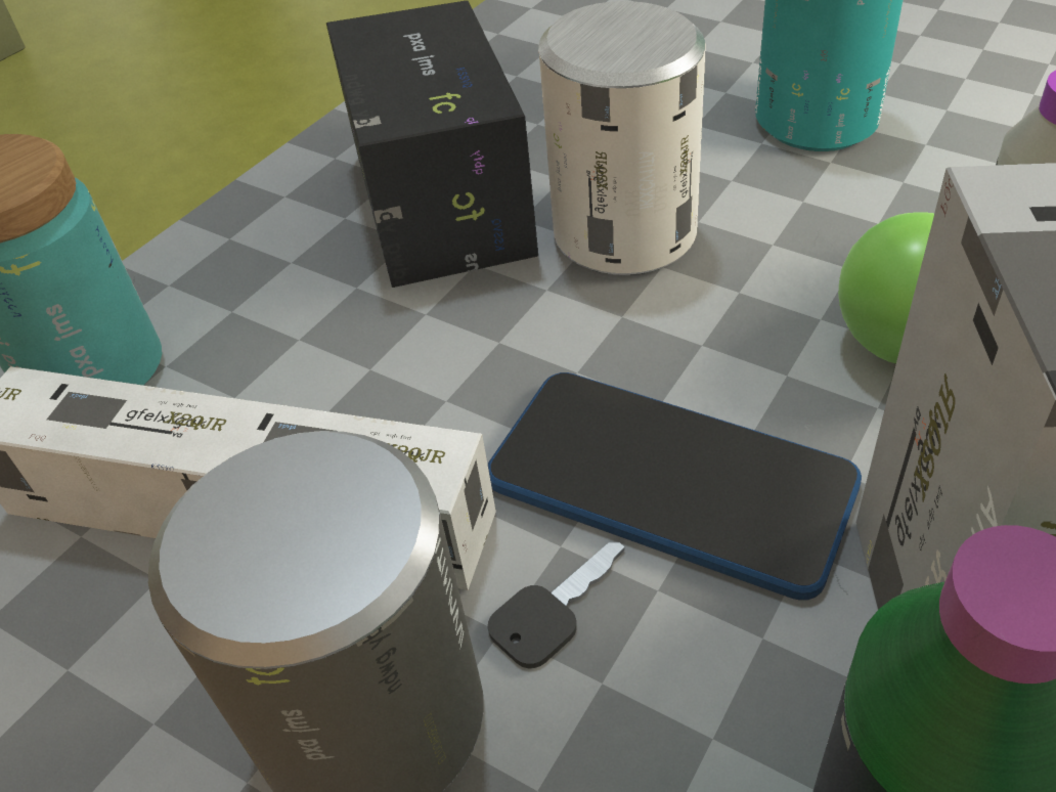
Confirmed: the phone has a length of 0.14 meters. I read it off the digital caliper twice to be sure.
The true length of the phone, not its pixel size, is 0.14 meters.
